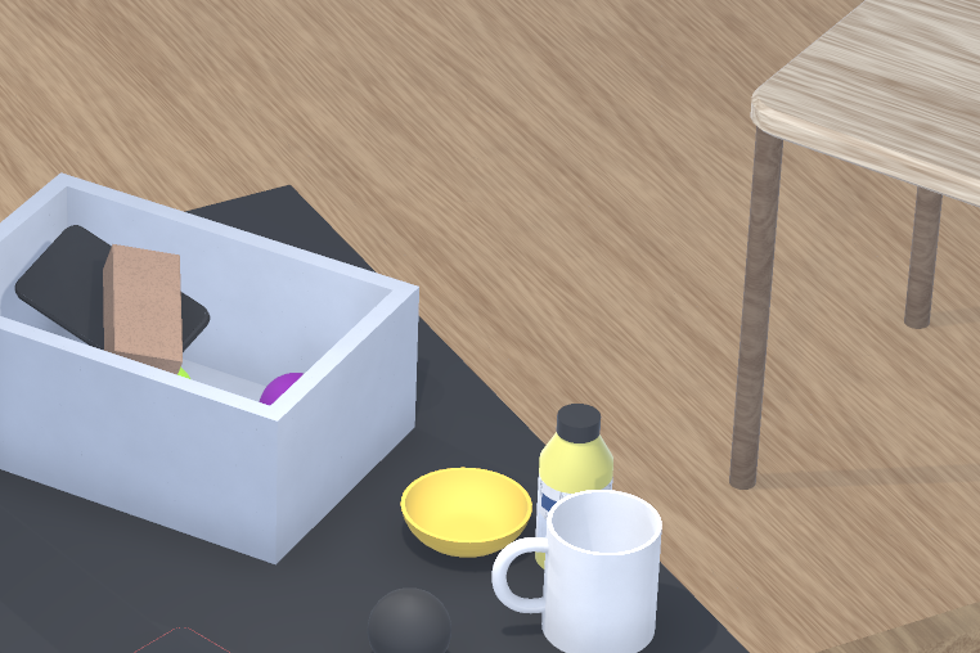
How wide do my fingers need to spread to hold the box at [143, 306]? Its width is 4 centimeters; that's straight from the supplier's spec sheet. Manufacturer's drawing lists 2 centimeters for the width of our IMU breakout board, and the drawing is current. 4 centimeters
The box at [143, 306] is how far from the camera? ~257 centimeters
